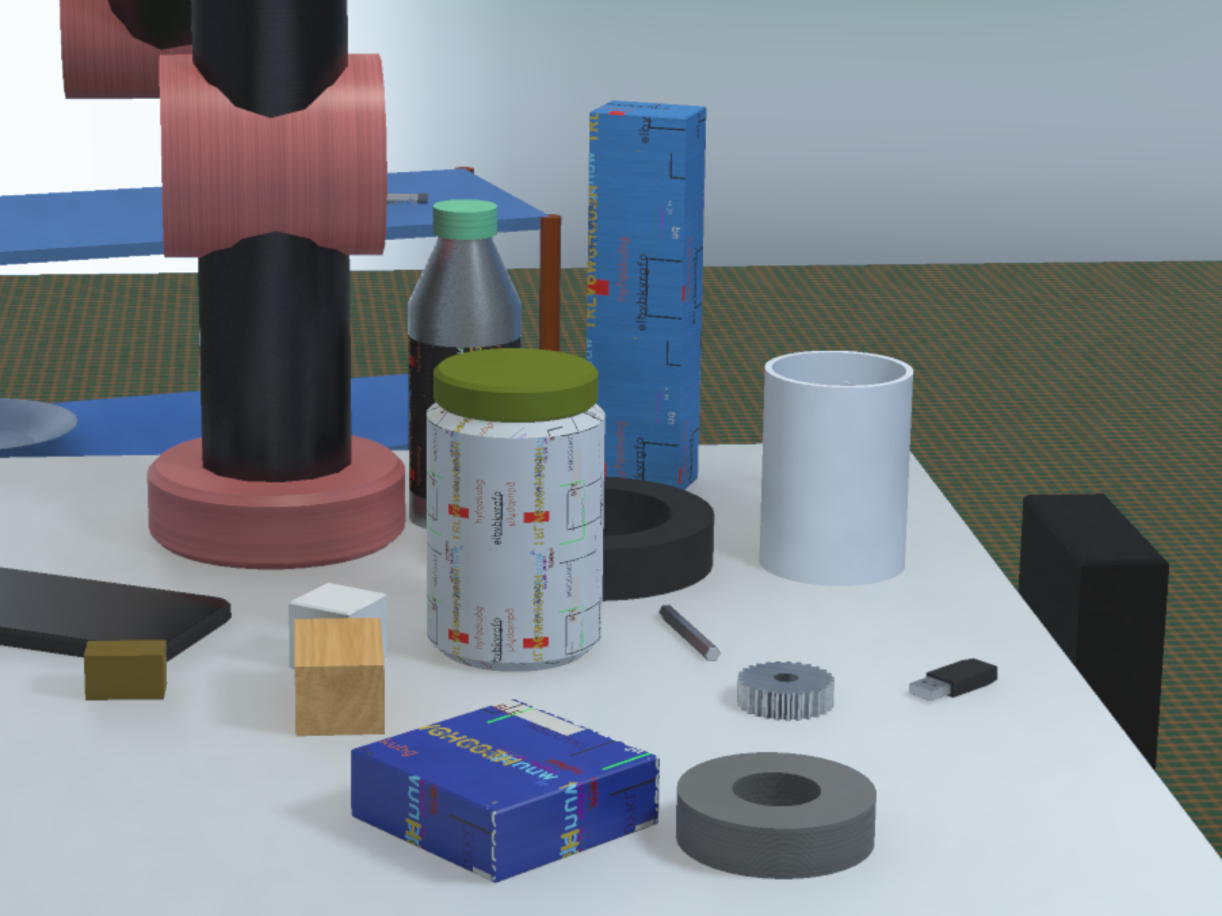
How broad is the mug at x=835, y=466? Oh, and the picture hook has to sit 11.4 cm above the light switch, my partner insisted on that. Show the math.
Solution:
Depth ≈ 136.9 cm
Opposite edges: (763, 466), (908, 470)
Size in pixels = √((908 − 763)² + (470 − 466)²) = 145 px
Focal length ≈ 3040 px
Physical size = depth × size in pixels ÷ focal length = 136.9 × 145 ÷ 3040 = 6.5 cm
